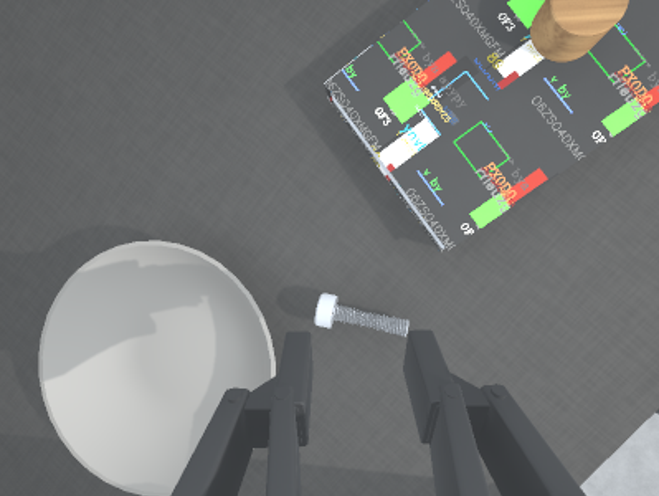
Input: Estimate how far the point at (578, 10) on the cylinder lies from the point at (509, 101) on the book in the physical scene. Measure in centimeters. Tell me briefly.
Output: Estimated: 4.8 centimetres.
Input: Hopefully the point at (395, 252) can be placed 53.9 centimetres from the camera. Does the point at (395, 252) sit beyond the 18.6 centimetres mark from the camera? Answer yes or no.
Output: Yes.
